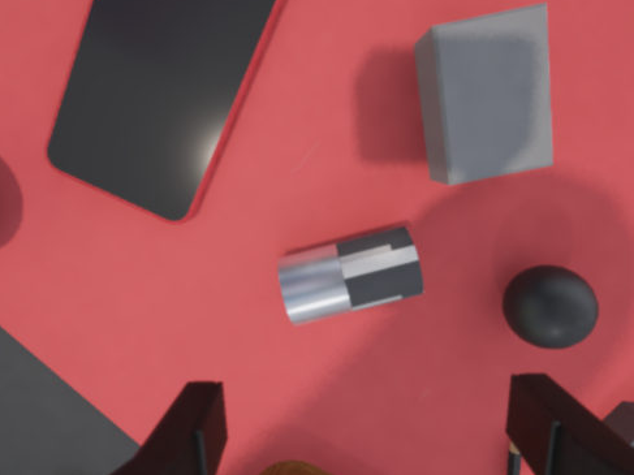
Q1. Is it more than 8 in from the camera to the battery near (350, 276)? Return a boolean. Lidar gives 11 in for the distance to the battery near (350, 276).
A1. True

